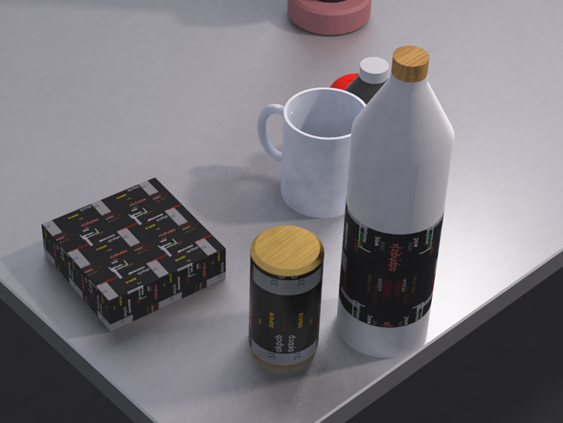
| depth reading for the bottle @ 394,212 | 121 centimetres |
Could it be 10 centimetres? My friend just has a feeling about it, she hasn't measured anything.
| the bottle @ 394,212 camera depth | 121 centimetres |
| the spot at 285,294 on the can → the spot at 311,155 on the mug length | 22 centimetres |
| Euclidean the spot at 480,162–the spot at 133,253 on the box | 42 centimetres |
